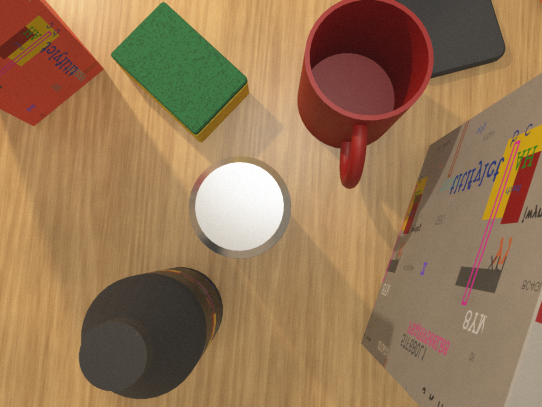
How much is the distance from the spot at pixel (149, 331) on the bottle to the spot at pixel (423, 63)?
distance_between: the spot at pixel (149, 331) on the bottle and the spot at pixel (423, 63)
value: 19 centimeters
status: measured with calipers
According to the information above, 19 centimeters.
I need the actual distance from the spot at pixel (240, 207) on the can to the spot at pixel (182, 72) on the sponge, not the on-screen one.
12.8 centimeters
